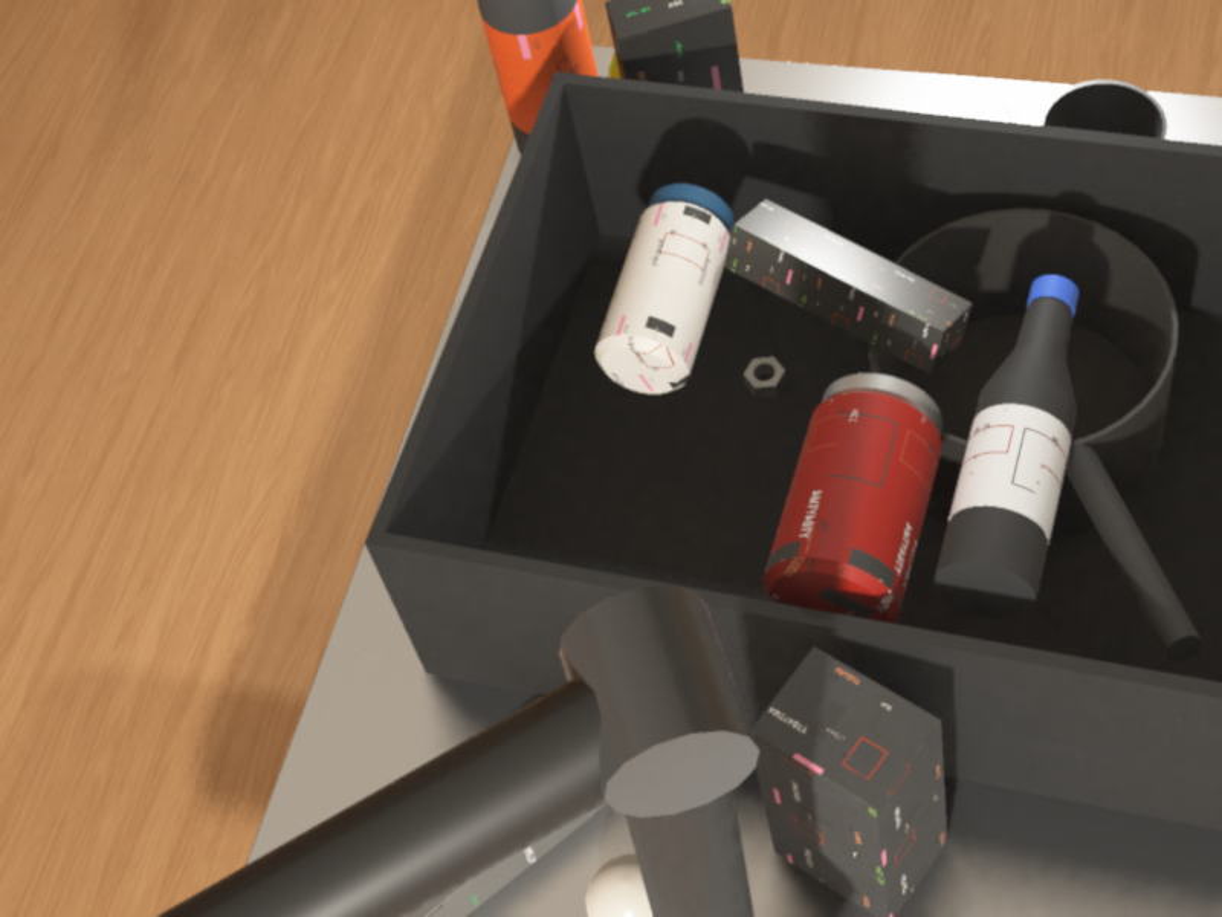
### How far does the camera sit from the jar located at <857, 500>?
I'd estimate 1.263 m.

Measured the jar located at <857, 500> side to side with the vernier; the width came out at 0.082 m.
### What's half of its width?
Going by the figure you gave, it's 0.041 m.

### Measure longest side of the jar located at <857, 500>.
It's 0.156 m long.

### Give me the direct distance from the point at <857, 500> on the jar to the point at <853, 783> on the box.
0.18 m

